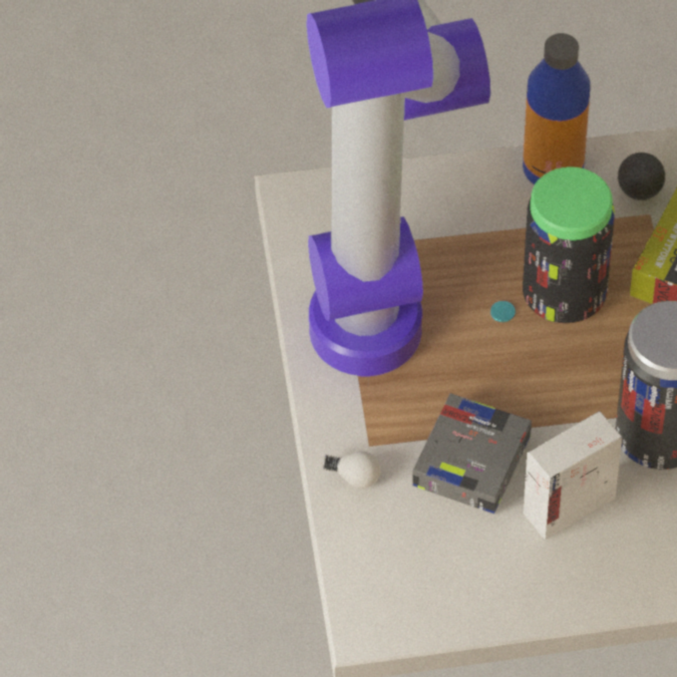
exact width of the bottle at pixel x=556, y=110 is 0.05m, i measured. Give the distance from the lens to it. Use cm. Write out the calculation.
Actual size ≈ 5.0 cm (as stated)
Edge pixels: (525, 107), (588, 111)
Size in the image = √((588 - 525)² + (111 - 107)²) = 63 px
Focal length ≈ 3280 px
Depth = focal length · actual size / size in the image = 3280 · 5.0 / 63 = 260.3 cm
